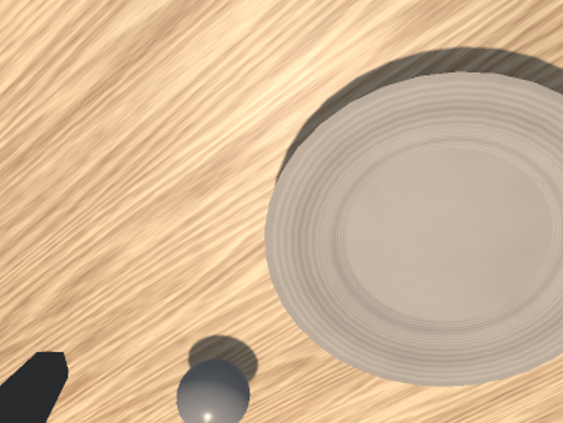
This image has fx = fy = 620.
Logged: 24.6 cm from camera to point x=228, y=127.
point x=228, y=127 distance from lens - 24.6 cm
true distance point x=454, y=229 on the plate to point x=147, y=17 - 14.4 cm
